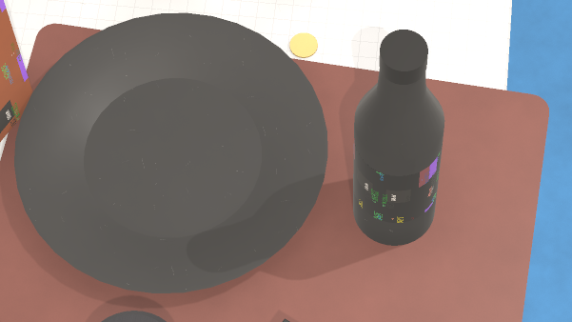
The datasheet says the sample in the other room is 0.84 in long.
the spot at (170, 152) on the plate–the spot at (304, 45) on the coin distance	5.4 in.
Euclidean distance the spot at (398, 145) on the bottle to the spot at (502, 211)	6.8 in.
